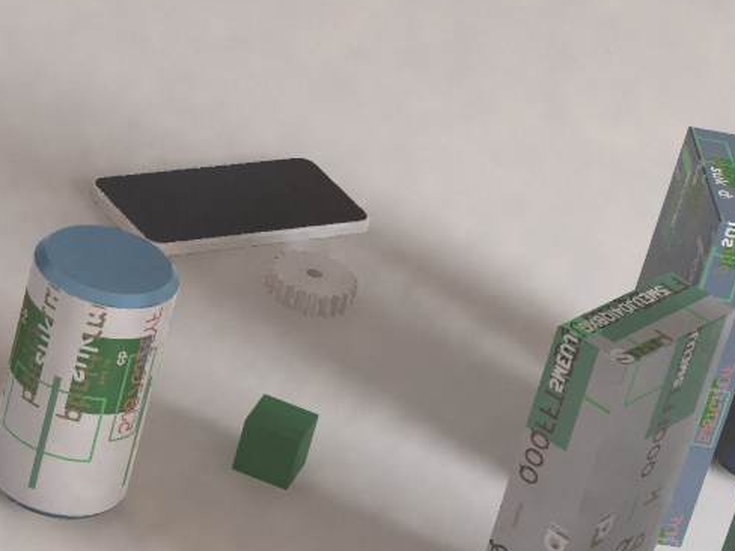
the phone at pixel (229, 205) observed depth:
202 centimetres
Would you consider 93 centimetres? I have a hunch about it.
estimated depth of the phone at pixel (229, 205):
202 centimetres
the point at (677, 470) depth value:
173 centimetres
